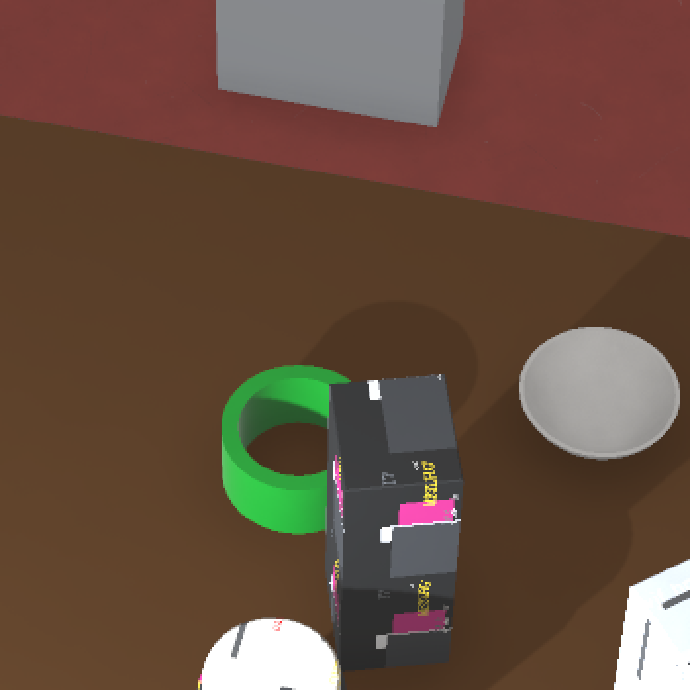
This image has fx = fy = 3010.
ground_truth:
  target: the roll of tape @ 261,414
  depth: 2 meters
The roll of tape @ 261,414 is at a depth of 2 meters.
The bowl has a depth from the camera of 2.04 meters.
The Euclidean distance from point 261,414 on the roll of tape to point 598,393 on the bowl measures 0.23 meters.
